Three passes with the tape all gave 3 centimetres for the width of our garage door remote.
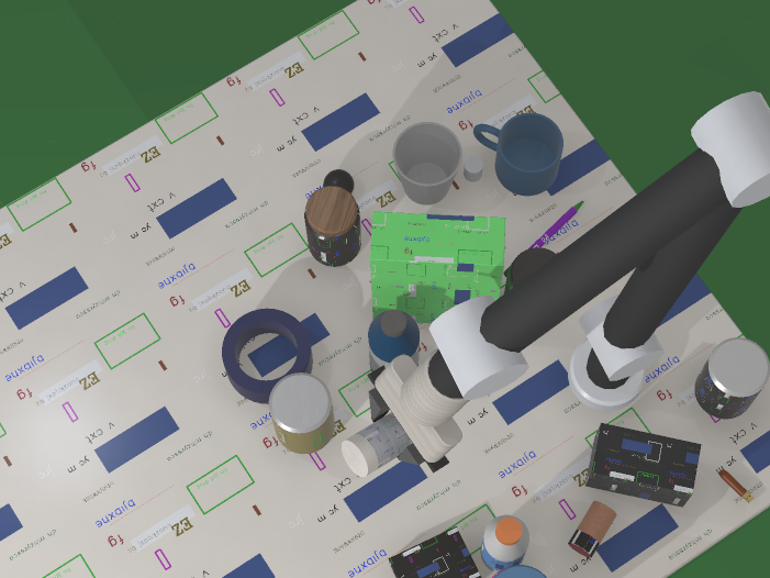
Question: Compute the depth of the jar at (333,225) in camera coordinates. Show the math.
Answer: Real size ≈ 6.6 cm
Edges: (306, 228), (360, 224)
Size in the image = √((360 - 306)² + (228 - 224)²) = 54 px
Focal length ≈ 1710 px
Depth = focal length × real size / size in the image = 1710 × 6.6 / 54 = 209.0 cm
